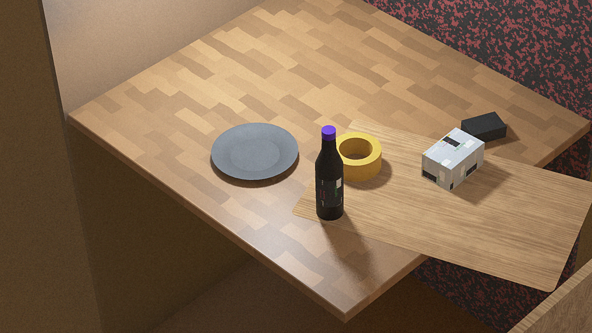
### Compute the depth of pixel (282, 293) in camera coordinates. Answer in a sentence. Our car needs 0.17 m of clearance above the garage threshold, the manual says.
The depth at pixel (282, 293) is 3.79 m.

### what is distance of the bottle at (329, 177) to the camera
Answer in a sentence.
The range from the camera to the bottle at (329, 177) is 2.65 m.

